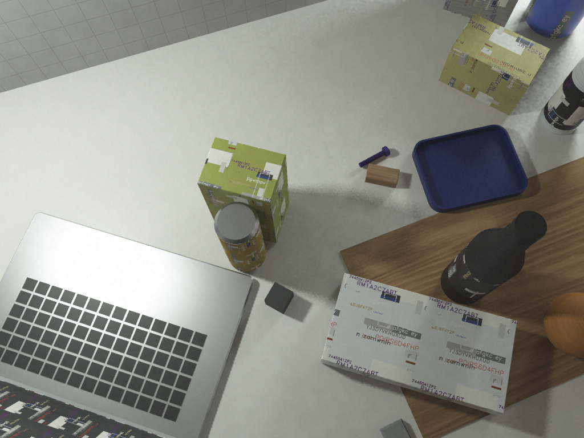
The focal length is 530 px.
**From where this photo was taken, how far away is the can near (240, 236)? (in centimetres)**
61.4 centimetres.

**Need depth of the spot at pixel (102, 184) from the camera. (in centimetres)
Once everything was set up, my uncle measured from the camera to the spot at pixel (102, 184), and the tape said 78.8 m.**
I think there's been a mix-up: it looks like 78.8 centimetres, not 78.8 m.

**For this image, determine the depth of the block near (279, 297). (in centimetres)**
69.5 centimetres.

